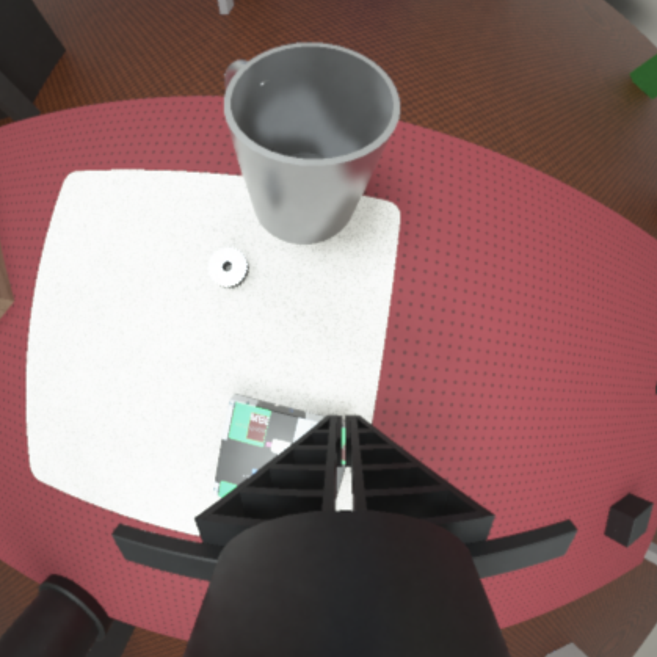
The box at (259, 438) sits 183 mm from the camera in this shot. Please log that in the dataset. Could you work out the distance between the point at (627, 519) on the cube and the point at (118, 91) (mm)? 1667 millimetres
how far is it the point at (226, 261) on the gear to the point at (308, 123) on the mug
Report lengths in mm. 99 millimetres
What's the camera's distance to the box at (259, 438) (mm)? 183 millimetres
